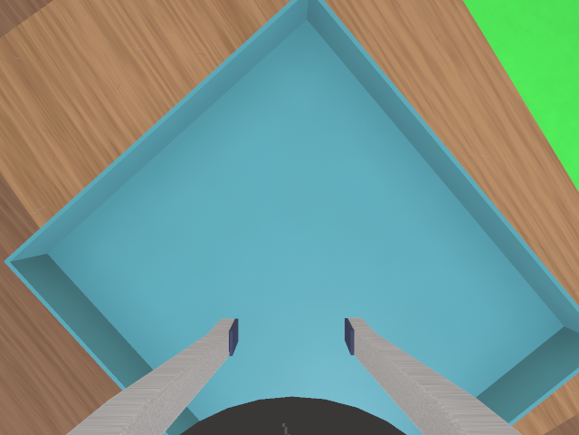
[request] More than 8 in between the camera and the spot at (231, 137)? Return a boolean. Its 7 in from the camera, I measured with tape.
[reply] False
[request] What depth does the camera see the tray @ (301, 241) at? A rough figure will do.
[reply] 7 in
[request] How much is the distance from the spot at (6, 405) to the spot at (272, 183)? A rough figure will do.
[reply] 9 in
